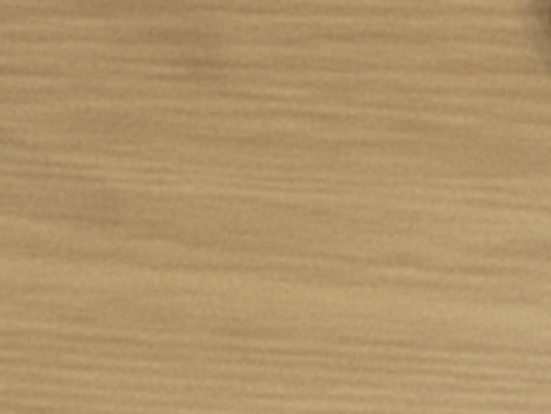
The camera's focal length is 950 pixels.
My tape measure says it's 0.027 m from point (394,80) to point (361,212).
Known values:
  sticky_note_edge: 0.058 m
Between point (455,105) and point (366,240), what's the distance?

about 0.032 m

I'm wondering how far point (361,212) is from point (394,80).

0.027 m

